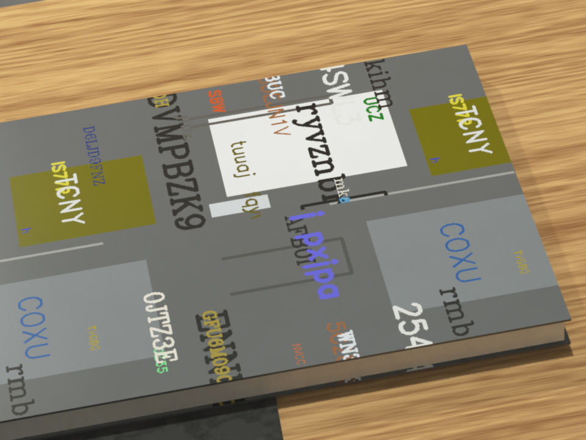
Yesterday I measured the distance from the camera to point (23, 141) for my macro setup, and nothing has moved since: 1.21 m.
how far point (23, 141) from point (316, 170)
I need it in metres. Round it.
0.15
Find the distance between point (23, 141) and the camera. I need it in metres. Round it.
1.21
